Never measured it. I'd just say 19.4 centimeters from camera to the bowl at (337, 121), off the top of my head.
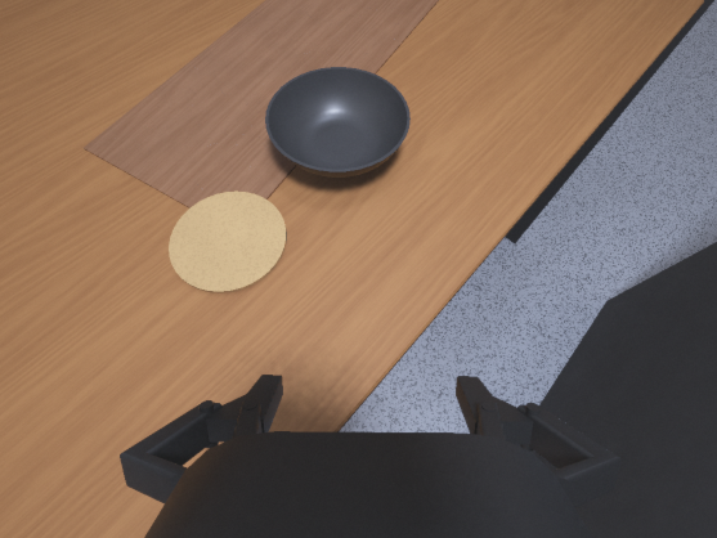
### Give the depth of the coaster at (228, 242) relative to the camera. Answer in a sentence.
In camera coordinates, the coaster at (228, 242) has a depth of 32.2 centimeters.

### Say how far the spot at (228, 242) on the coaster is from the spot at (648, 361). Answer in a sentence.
The vector from the spot at (228, 242) on the coaster to the spot at (648, 361) has a length of 73.9 centimeters.

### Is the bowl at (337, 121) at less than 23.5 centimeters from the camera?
No.

